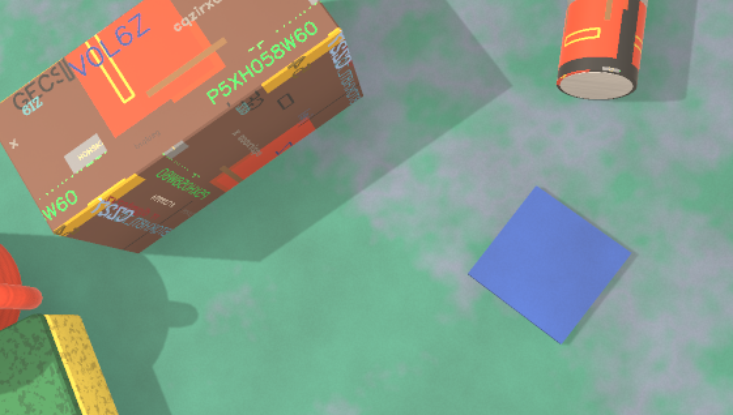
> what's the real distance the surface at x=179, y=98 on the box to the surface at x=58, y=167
About 54 mm
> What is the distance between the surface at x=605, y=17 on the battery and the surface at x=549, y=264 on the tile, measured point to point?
About 105 mm
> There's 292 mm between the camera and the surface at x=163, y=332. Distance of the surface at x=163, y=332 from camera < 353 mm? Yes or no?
Yes
